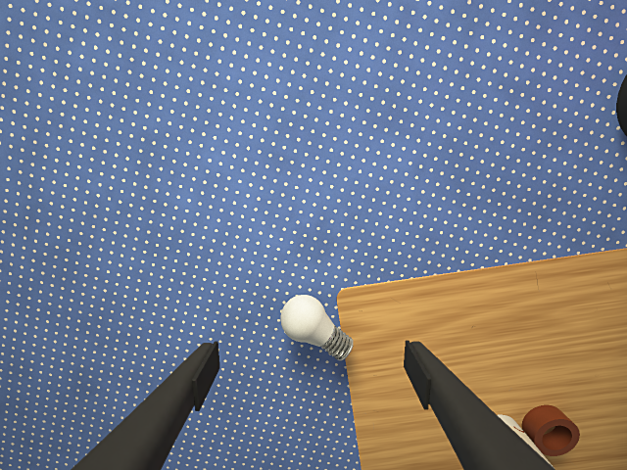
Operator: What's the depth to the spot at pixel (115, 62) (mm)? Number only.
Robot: 251
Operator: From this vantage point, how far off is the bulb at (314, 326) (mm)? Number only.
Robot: 254
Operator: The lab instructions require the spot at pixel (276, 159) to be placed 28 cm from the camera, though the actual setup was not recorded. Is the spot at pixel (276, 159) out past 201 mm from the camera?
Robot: yes
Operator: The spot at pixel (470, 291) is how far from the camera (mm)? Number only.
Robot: 290
